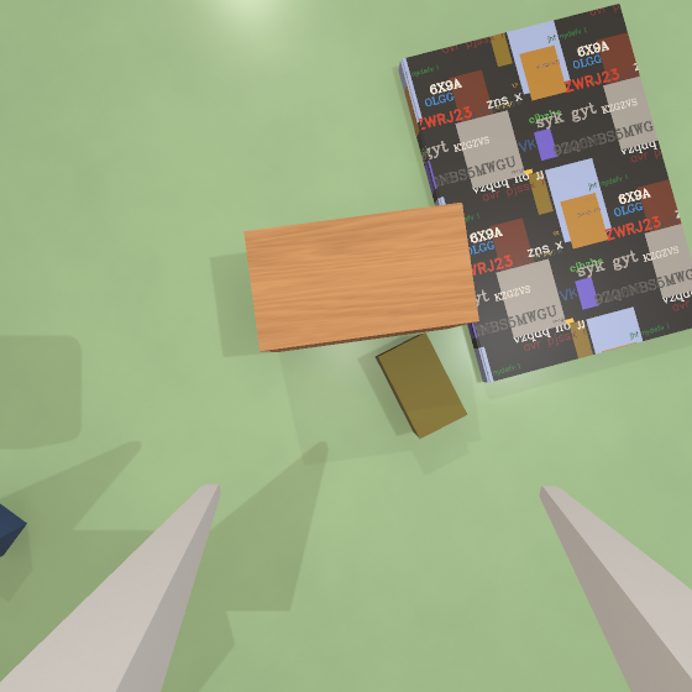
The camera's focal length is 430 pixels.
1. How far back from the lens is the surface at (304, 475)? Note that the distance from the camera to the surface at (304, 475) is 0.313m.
It's 0.313m.
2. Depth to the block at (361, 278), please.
0.244m from the camera.
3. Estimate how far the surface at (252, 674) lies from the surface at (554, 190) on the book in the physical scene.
0.405m
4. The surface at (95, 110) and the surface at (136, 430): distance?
I get 0.235m.
